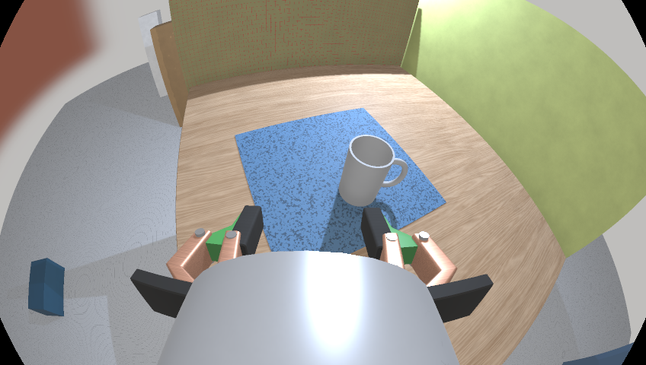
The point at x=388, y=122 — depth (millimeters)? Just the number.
519

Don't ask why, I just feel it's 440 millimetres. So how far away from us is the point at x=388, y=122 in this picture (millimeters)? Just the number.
519

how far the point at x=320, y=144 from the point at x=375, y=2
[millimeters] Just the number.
578

